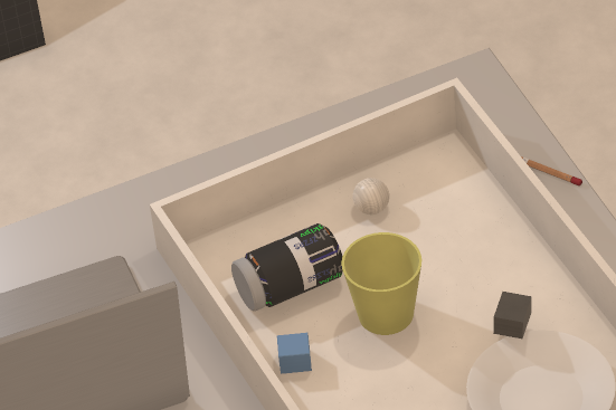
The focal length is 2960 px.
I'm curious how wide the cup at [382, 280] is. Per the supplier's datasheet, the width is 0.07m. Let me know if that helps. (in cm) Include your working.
Physical size = 7.0 cm (from the question)
Answer: 7.0 cm
